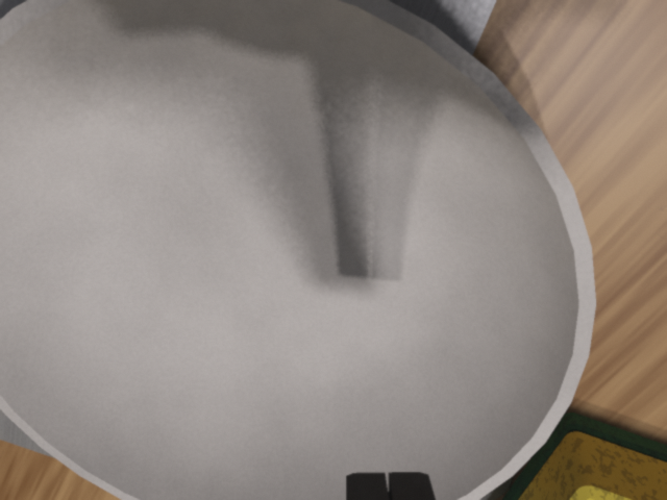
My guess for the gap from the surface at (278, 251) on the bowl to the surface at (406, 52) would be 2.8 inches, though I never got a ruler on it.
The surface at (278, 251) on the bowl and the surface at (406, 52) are 2.5 inches apart.
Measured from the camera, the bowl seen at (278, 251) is 6.3 inches away.
